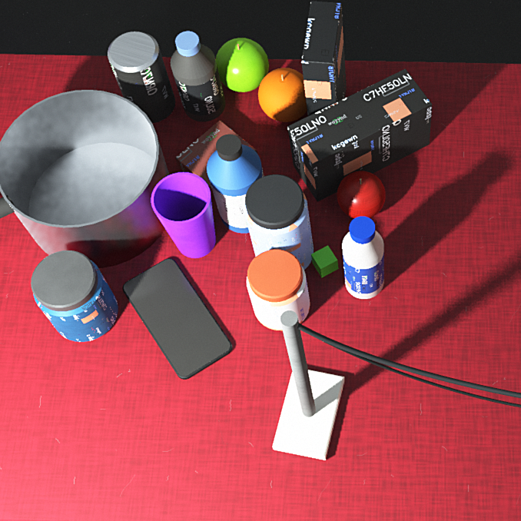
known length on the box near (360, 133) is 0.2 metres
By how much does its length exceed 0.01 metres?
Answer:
0.19 metres
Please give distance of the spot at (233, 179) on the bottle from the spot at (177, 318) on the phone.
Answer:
0.19 metres
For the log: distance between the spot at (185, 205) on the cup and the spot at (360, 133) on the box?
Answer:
0.25 metres
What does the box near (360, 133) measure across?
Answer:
0.11 metres
